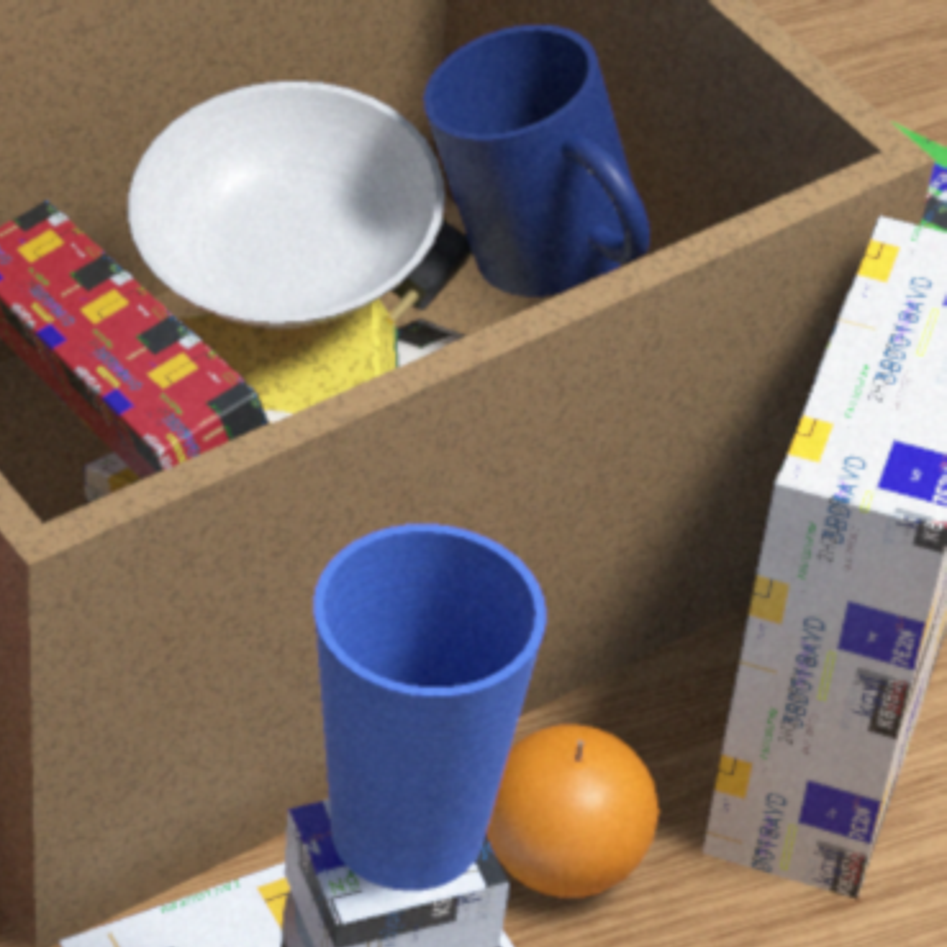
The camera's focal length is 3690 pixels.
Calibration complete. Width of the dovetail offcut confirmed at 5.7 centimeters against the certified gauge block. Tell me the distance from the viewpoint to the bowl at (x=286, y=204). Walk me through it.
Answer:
Real size ≈ 12.4 cm
Edges: (129, 205), (442, 205)
Size in the image = 442 - 129 = 313 px
Distance = focal length × real size / size in the image = 3690 × 12.4 / 313 = 146.2 cm
